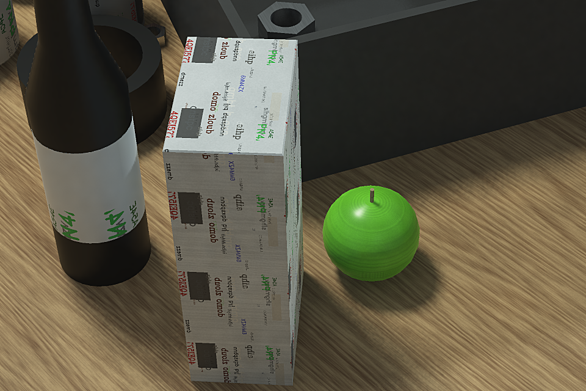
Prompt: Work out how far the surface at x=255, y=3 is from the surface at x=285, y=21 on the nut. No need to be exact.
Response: About 4 cm.

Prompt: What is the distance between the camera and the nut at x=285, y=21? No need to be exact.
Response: It's roughly 103 cm from the lens.

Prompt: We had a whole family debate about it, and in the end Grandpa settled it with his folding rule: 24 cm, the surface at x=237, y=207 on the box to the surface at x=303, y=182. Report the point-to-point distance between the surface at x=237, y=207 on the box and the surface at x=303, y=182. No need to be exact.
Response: That's given as 24 cm.

